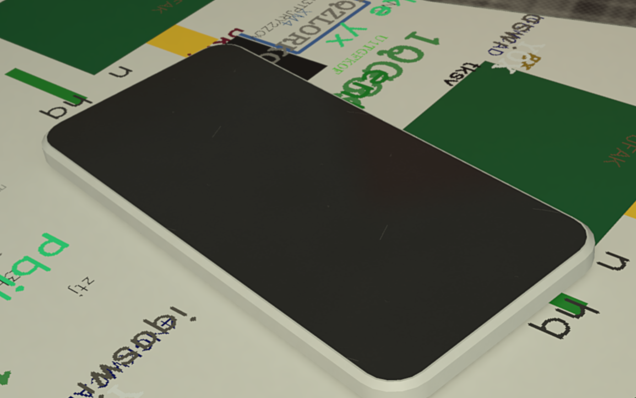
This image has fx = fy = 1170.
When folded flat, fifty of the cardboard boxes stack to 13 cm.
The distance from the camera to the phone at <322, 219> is 30.9 cm.
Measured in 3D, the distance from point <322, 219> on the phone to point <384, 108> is 6.6 cm.
